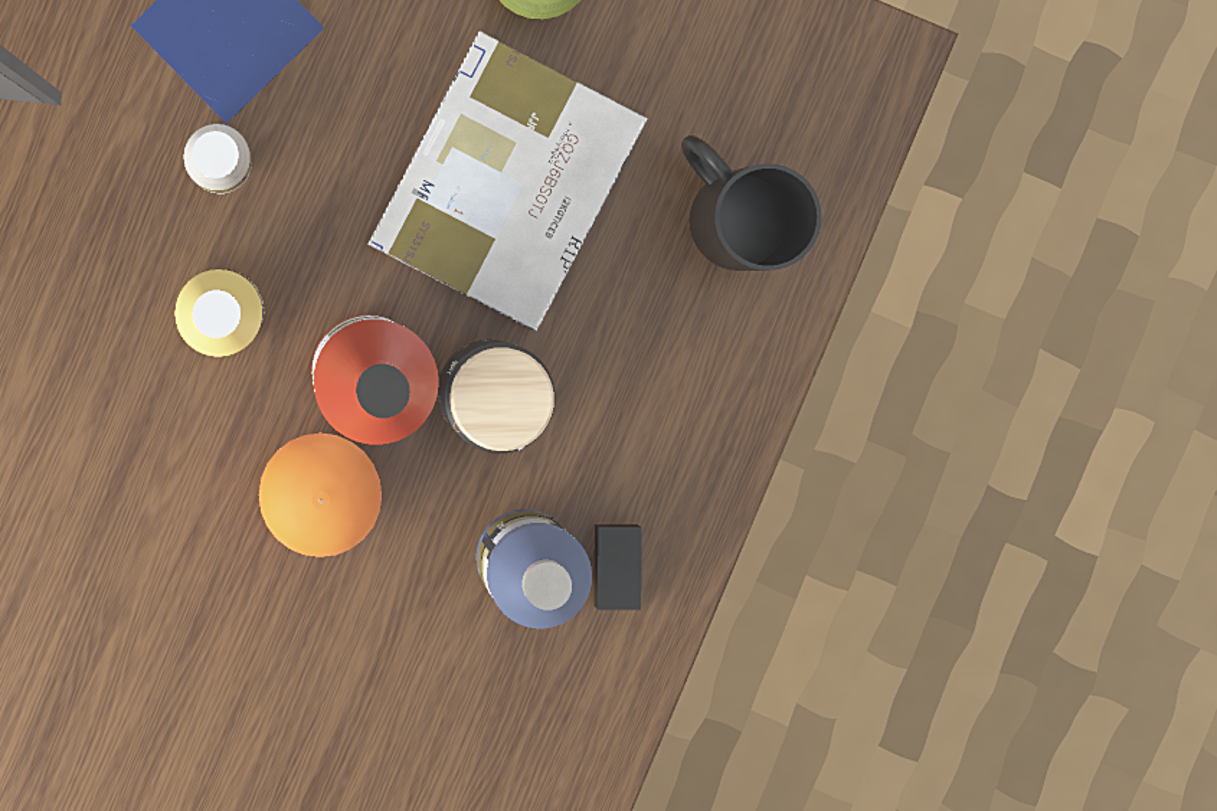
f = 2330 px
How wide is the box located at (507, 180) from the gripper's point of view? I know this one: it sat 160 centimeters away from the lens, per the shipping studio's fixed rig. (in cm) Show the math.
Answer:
Depth = 160.0 cm (as stated)
Edge pixels: (423, 137), (590, 224)
Size in pixels = √((590 - 423)² + (224 - 137)²) = 188 px
Real size = depth × size in pixels / focal length = 160.0 × 188 / 2330 = 12.9 cm
